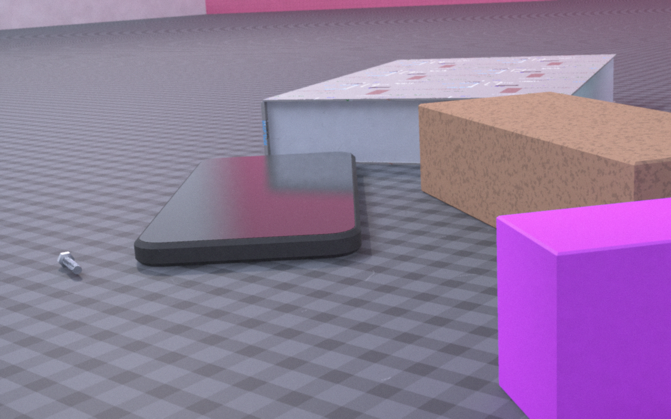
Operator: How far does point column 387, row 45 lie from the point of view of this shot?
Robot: 137 centimeters
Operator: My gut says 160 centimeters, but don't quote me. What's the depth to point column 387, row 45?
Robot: 137 centimeters
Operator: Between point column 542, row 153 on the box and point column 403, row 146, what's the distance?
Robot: 16.9 centimeters
